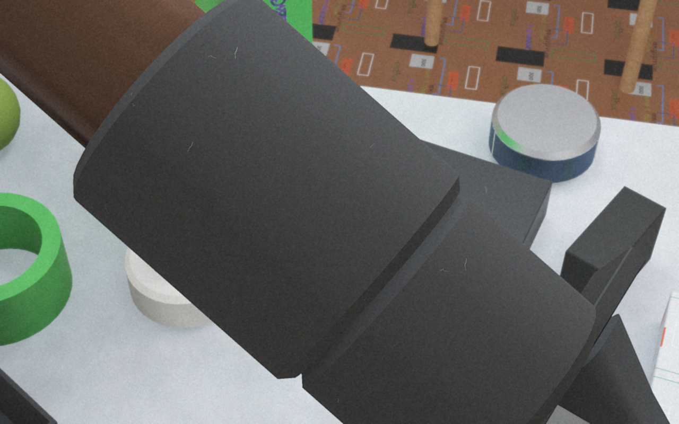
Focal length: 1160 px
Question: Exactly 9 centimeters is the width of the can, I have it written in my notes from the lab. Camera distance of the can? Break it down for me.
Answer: Real size = 9.0 cm, as given
Edges: (492, 111), (596, 149)
Size in pixels = √((596 - 492)² + (149 - 111)²) = 111 px
Distance = focal length · real size / size in pixels = 1160 · 9.0 / 111 = 94.1 cm
